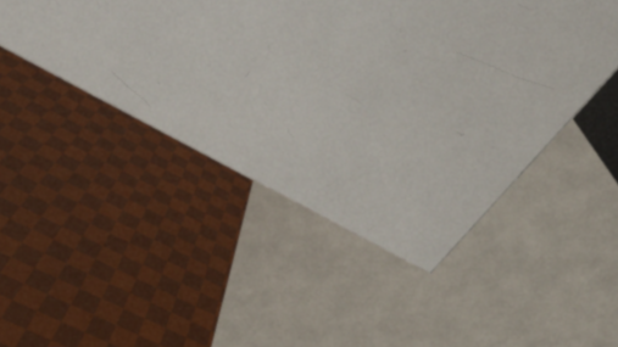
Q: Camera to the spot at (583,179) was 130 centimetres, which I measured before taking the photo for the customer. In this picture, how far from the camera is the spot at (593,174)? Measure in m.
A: 1.293
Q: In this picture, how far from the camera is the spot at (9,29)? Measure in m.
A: 0.227
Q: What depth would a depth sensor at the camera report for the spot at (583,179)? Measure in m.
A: 1.3
